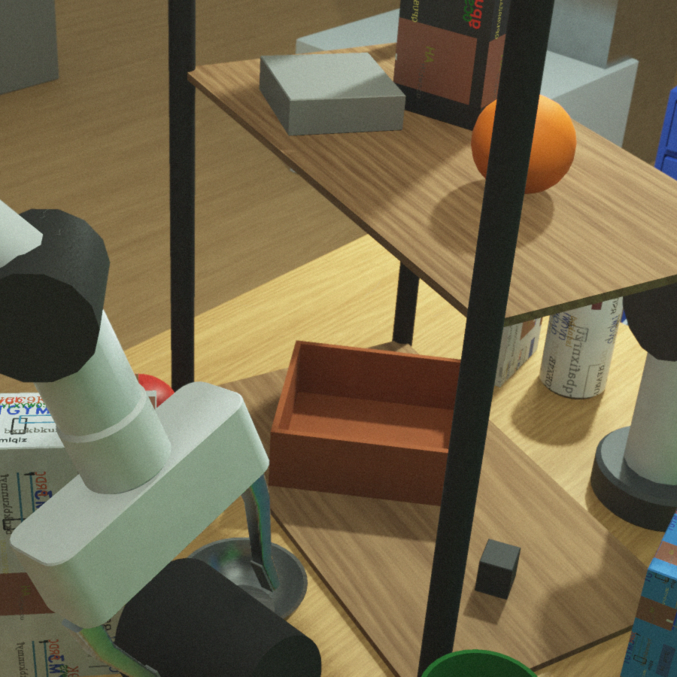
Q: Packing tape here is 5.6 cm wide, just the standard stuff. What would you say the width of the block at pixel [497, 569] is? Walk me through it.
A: Distance ~ 94.6 cm
Edge pixels: (479, 564), (515, 574)
Size in pixels = sqrt((515 - 479)**2 + (574 - 564)**2) = 37 px
Focal length ~ 1250 px
Actual size = distance * size in pixels / focal length = 94.6 * 37 / 1250 = 2.8 cm
